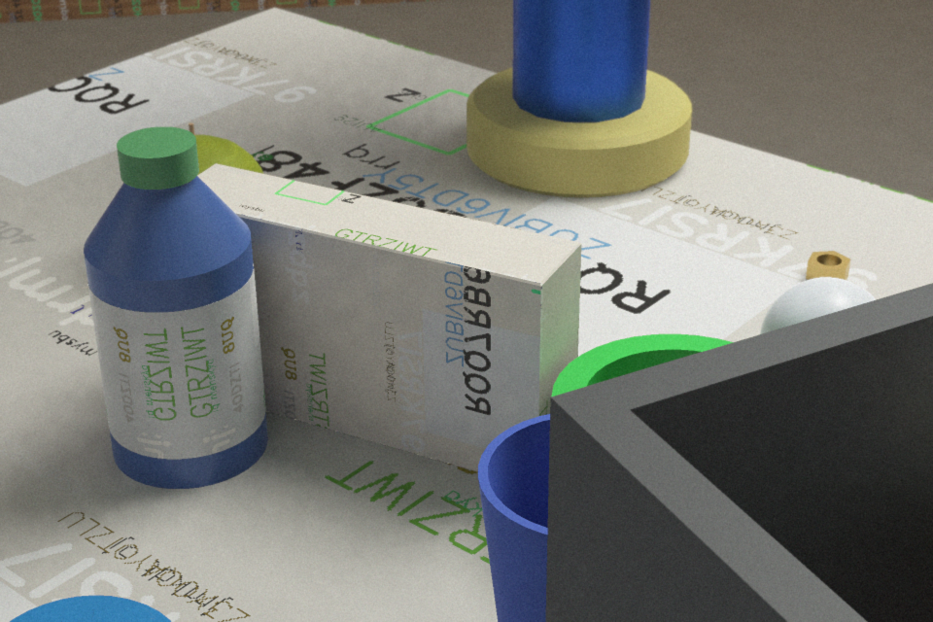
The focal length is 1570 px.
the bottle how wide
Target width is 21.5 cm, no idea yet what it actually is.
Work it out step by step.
Distance ≈ 62.3 cm
Opposite edges: (92, 316), (256, 298)
Size in pixels = √((256 − 92)² + (316 − 298)²) = 165 px
Actual size = distance × size in pixels / focal length = 62.3 × 165 / 1570 = 6.5 cm
